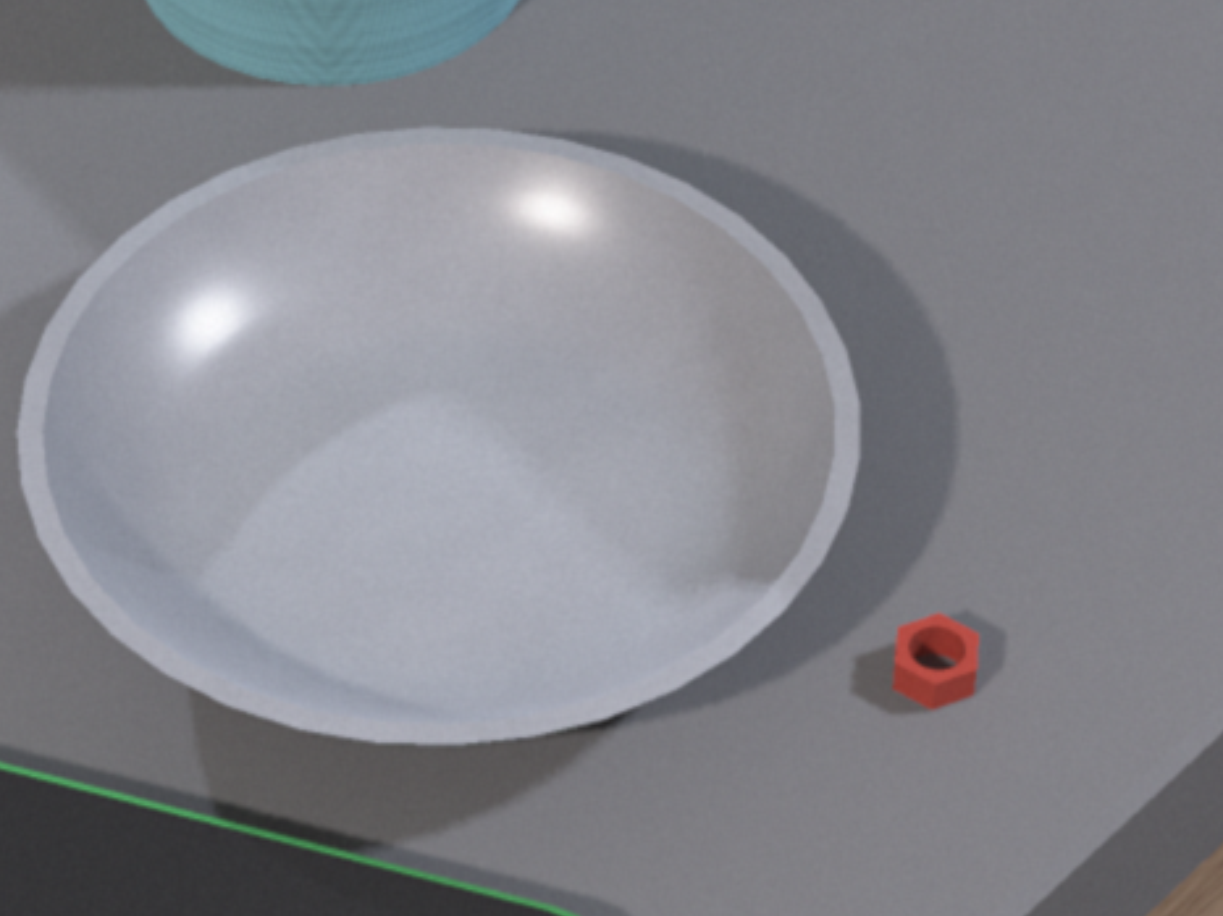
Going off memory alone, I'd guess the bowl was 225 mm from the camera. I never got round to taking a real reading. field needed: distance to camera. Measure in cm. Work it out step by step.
Actual size: about 10.0 cm
Opposite edges: (19, 438), (859, 438)
Size in pixels = 859 - 19 = 840 px
Focal length: about 4550 px
Distance = focal length * actual size / size in pixels = 4550 * 10.0 / 840 = 54.2 cm
